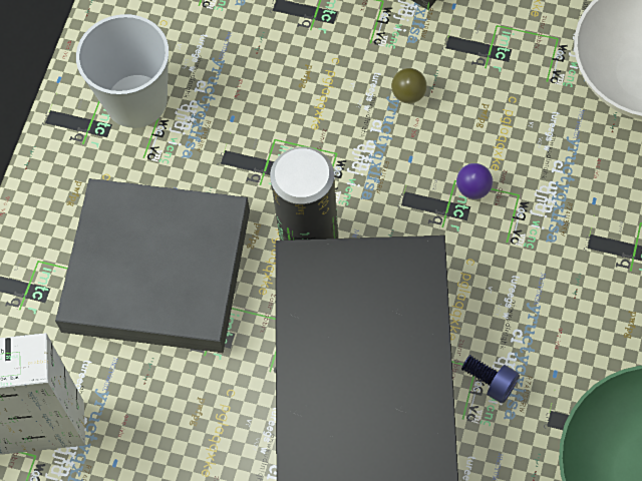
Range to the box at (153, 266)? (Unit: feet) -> 4.5 feet
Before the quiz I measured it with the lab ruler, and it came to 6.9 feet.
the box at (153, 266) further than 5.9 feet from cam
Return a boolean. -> true
